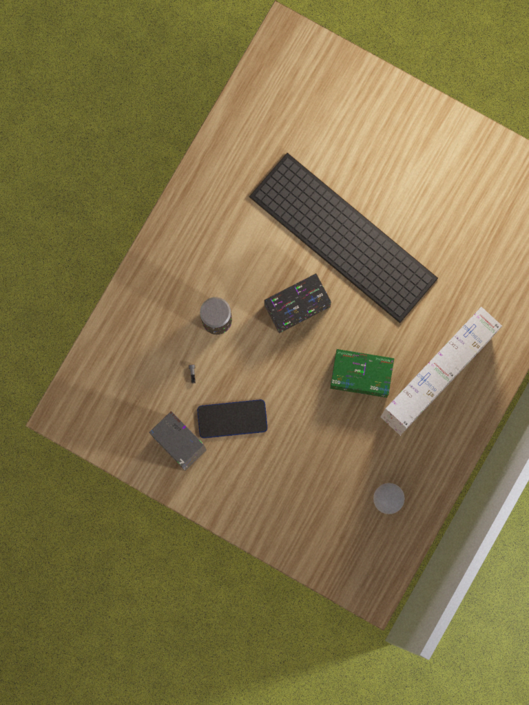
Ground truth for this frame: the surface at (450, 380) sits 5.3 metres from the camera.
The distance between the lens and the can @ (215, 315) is 5.4 metres.
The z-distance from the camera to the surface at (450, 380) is 5.3 metres.
